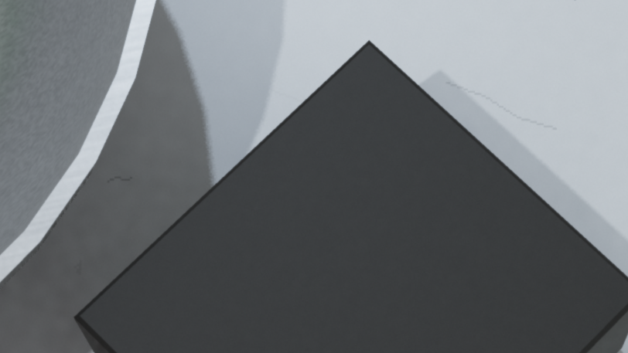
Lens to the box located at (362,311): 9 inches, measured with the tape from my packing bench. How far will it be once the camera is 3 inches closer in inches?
6
